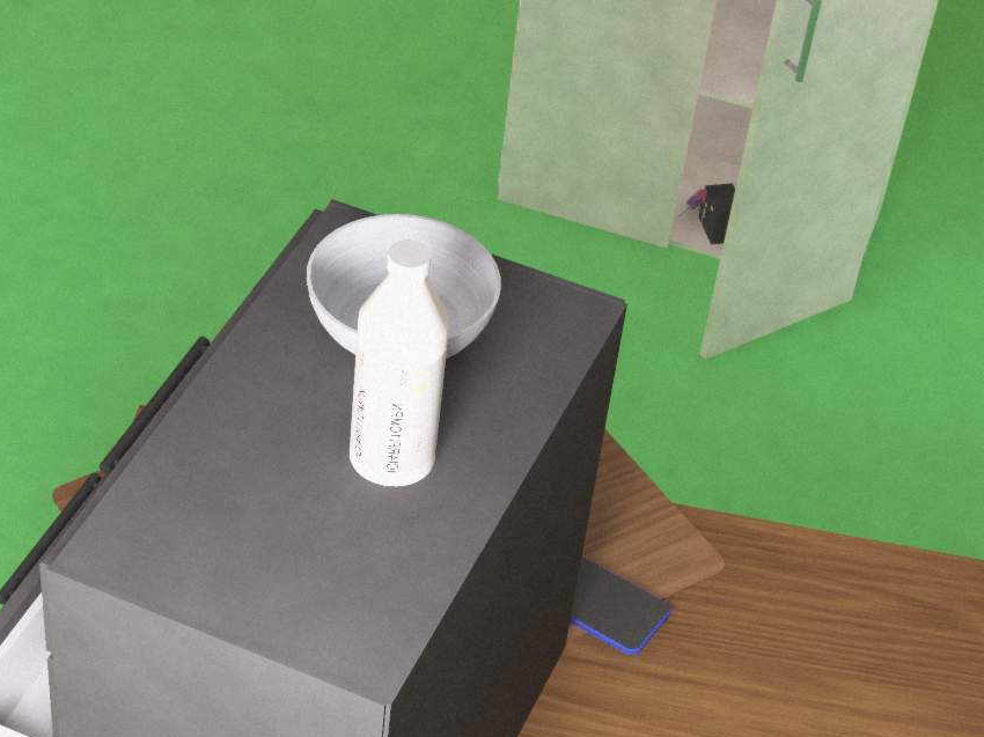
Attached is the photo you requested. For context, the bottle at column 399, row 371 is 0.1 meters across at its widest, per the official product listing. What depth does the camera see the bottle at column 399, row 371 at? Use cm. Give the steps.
Real size = 10.0 cm (given)
Opposite edges: (355, 359), (444, 366)
Size in the image = √((444 − 355)² + (366 − 359)²) = 89 px
Focal length ≈ 2280 px
Distance from the camera = focal length × real size / size in the image = 2280 × 10.0 / 89 = 256.2 cm
